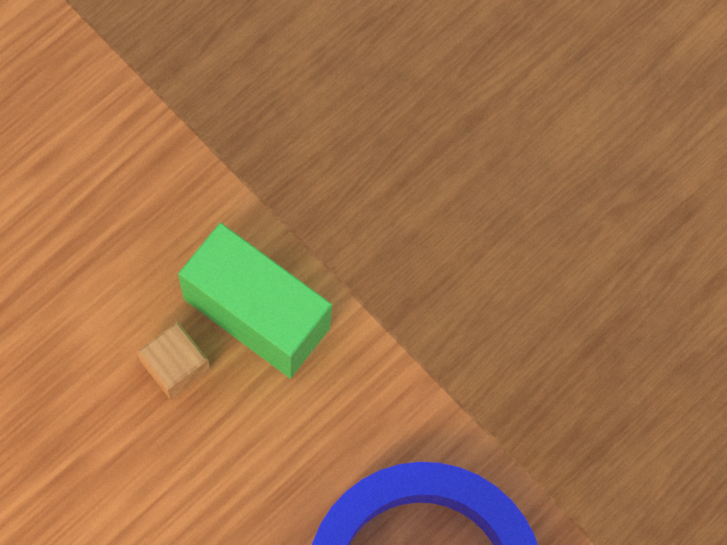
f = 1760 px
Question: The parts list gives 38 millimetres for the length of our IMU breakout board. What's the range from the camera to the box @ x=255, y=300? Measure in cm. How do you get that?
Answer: True size ≈ 7.2 cm
Edges: (193, 254), (316, 345)
Size in pixels = sqrt((316 - 193)^2 + (345 - 254)^2) = 153 px
Distance from the camera = focal length * true size / size in pixels = 1760 * 7.2 / 153 = 82.8 cm
